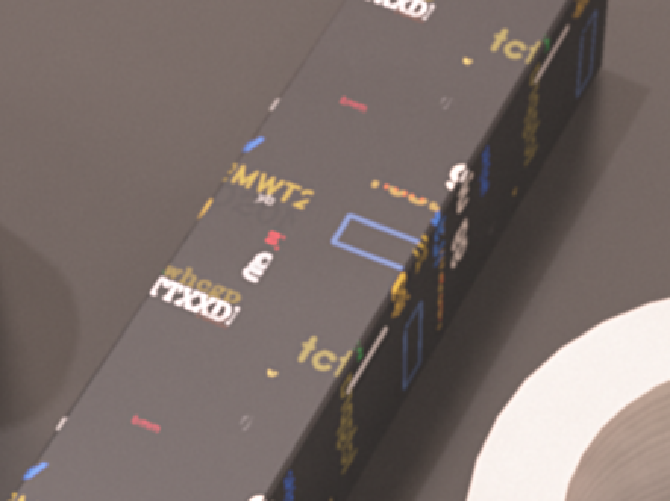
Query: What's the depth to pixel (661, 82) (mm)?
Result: 643
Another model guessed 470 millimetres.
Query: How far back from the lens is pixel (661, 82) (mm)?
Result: 643
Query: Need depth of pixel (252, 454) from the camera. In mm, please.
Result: 534
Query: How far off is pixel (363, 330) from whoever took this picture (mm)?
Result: 551
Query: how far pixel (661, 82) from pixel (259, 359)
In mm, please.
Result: 138
